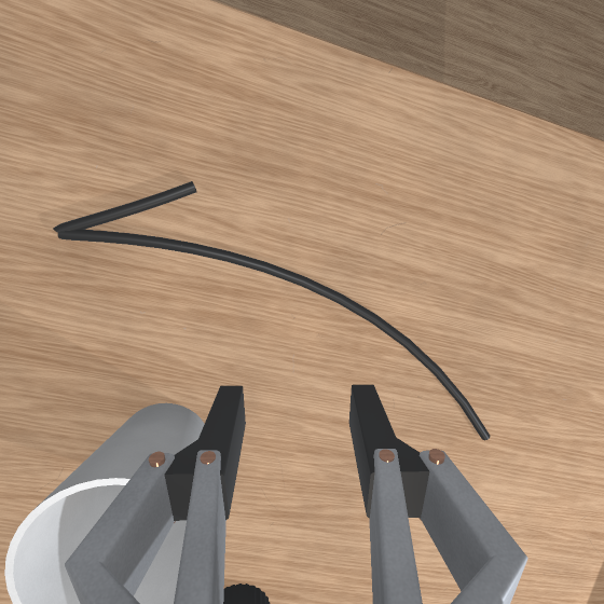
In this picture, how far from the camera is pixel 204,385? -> 0.248 metres.
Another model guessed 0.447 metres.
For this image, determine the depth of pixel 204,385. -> 0.248 metres.
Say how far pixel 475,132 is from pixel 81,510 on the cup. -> 0.323 metres.
